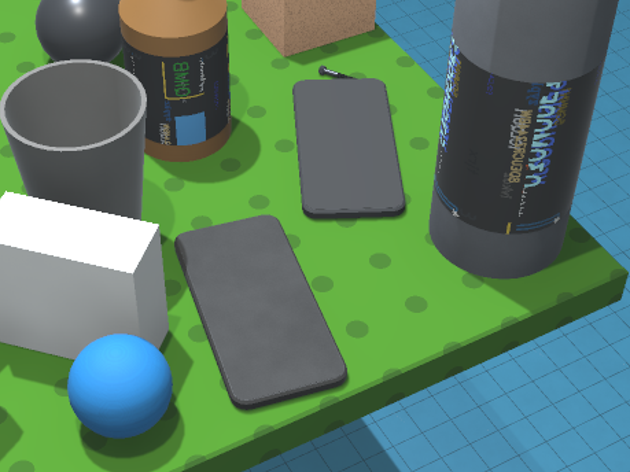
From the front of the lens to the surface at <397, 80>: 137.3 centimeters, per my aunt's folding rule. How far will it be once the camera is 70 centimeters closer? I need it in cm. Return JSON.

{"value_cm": 67.3}

